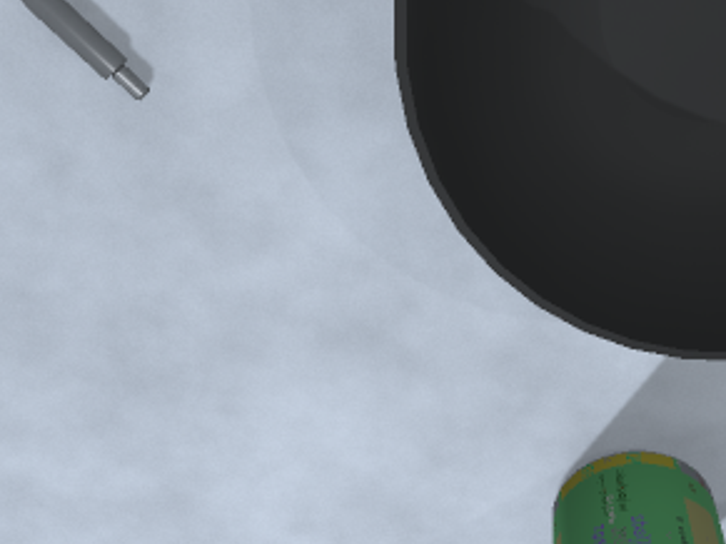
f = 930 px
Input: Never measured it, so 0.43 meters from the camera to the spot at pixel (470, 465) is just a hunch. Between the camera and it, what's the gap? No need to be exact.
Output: About 0.37 meters from the camera.
